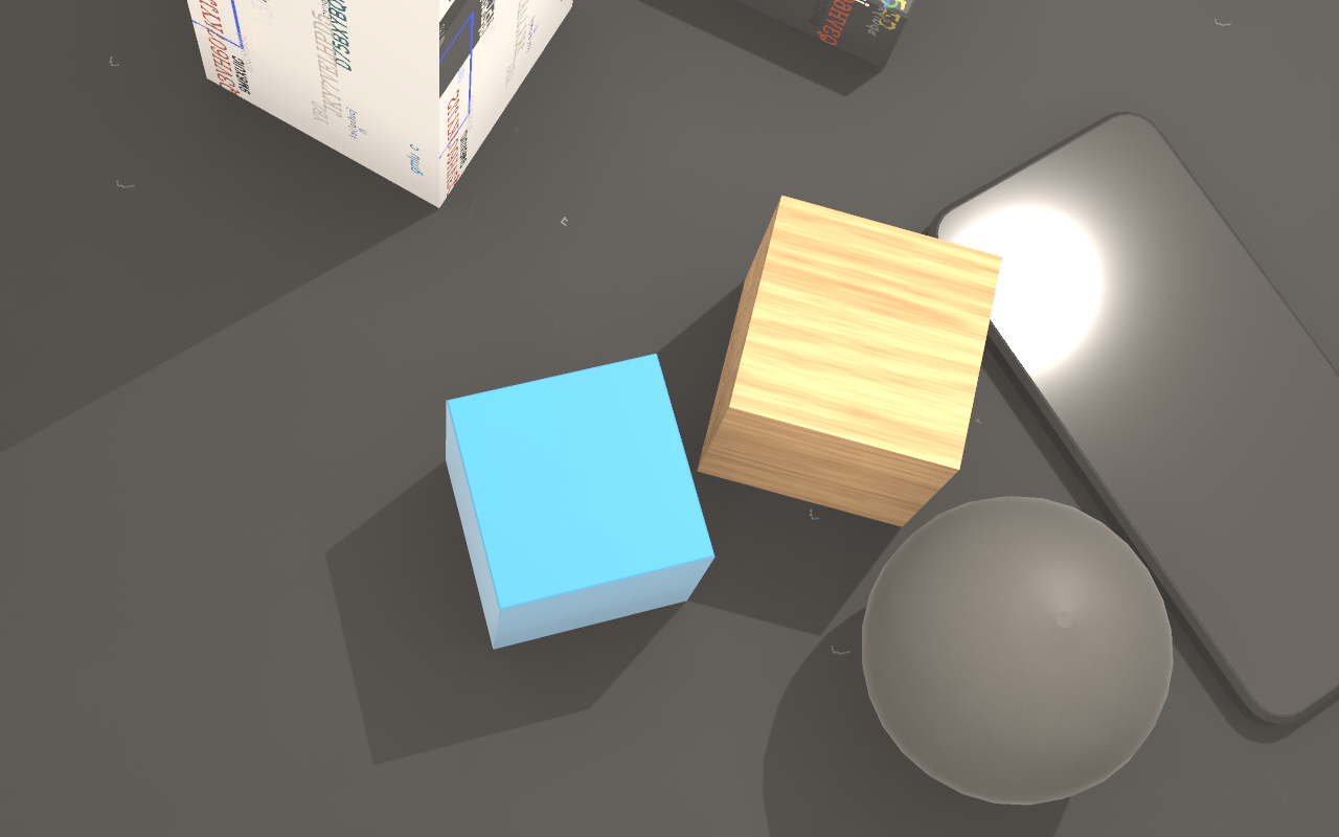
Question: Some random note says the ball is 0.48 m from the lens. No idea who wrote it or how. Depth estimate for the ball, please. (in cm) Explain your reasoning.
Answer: Real size: about 6.4 cm
Edges: (897, 549), (1135, 750)
Apparent size = sqrt((1135 - 897)^2 + (750 - 549)^2) = 312 px
Focal length: about 1830 px
Depth = focal length * real size / apparent size = 1830 * 6.4 / 312 = 37.5 cm
